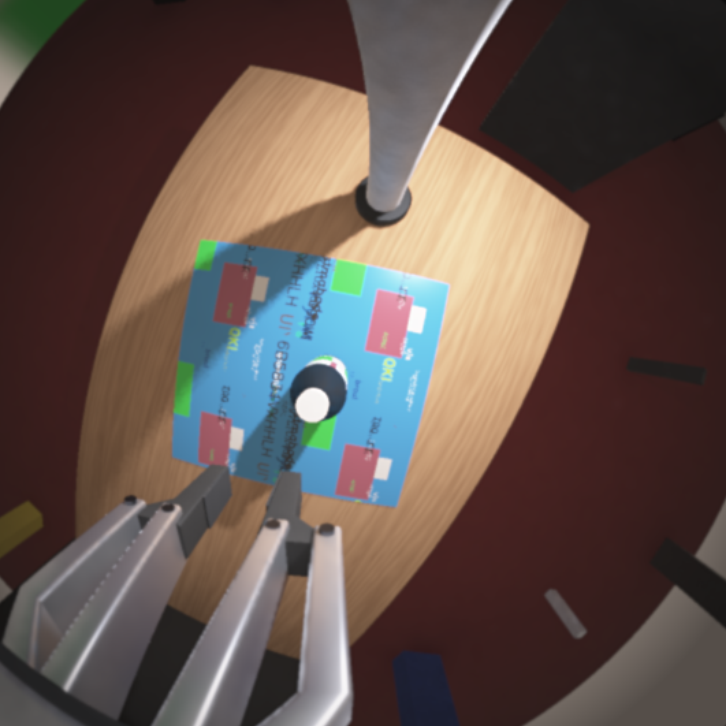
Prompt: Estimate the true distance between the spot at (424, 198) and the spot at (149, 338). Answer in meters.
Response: 0.53 m

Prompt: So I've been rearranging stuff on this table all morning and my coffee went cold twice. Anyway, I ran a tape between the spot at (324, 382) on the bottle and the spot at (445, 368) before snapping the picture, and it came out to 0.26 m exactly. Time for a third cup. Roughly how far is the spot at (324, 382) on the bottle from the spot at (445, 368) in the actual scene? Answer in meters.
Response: 0.26 m

